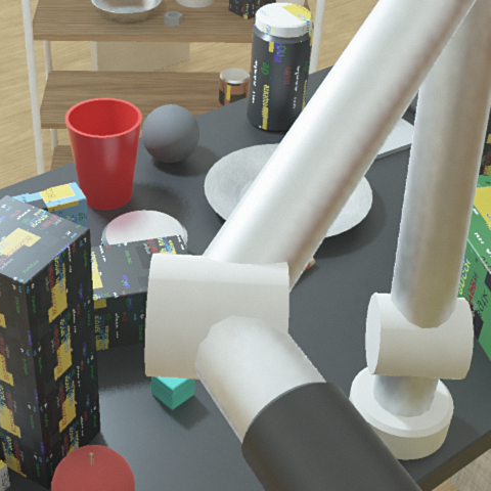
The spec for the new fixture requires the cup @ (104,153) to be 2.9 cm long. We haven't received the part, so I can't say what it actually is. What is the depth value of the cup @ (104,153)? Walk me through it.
Physical span ≈ 11.9 cm
Opposite edges: (103, 98), (103, 209)
Apparent span = 209 − 98 = 111 px
Focal length ≈ 920 px
Distance = focal length × physical span ÷ apparent span = 920 × 11.9 ÷ 111 = 98.6 cm
